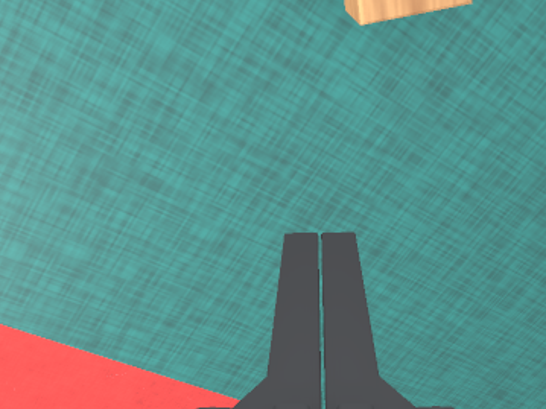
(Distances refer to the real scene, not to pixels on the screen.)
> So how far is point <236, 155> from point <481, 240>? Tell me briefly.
Roughly 146 mm in a straight line.
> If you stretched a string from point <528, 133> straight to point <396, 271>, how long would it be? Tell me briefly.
Close to 102 mm.
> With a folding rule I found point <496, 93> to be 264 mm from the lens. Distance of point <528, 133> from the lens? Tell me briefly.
It's 278 mm away.
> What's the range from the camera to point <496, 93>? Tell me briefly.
Depth: 264 mm.
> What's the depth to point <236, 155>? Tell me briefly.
266 mm.
